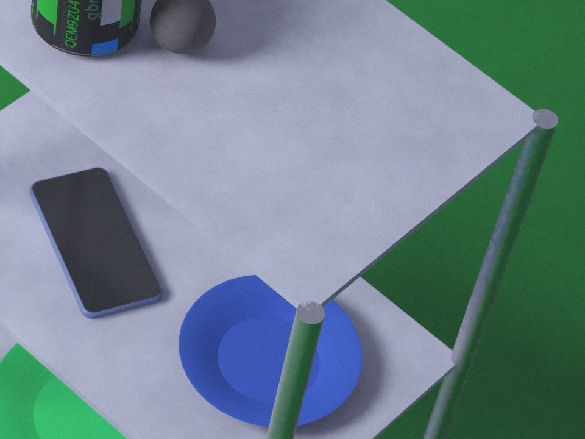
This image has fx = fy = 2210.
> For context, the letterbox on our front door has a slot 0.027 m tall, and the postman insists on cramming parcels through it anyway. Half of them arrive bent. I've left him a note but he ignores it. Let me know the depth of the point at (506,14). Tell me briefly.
Maybe 2.5 m.
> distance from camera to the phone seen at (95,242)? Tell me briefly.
Its depth is about 1.8 m.
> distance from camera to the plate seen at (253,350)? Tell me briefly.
1.8 m from the camera.
